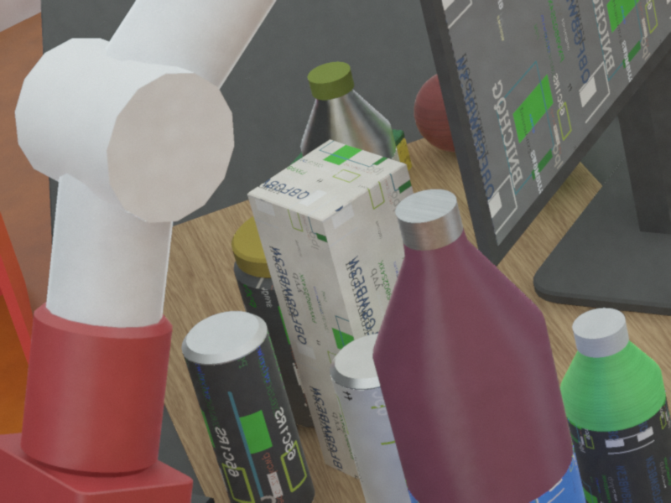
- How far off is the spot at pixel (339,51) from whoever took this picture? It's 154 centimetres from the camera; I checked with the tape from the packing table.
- Seen from the camera, the spot at pixel (339,51) lies at a depth of 154 centimetres.
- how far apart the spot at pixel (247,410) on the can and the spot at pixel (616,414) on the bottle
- In the real scene, the spot at pixel (247,410) on the can and the spot at pixel (616,414) on the bottle are separated by 17 centimetres, point to point.
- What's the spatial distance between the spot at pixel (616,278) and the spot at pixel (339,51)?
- The vector from the spot at pixel (616,278) to the spot at pixel (339,51) has a length of 38 centimetres.
